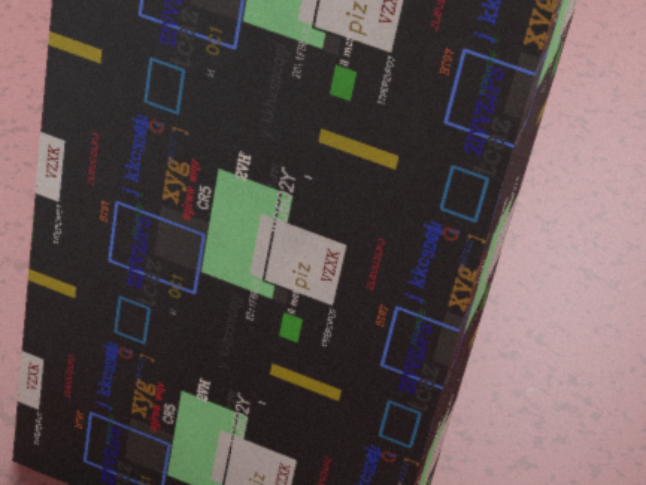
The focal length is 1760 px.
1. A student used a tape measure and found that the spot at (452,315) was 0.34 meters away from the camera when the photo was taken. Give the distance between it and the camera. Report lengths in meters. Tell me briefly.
It's 0.34 meters.
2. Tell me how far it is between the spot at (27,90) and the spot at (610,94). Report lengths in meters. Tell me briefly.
It comes to 0.189 meters.
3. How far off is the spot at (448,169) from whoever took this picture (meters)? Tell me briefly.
0.321 meters from the camera.
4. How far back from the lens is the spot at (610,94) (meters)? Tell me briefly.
The camera is 0.577 meters from the spot at (610,94).
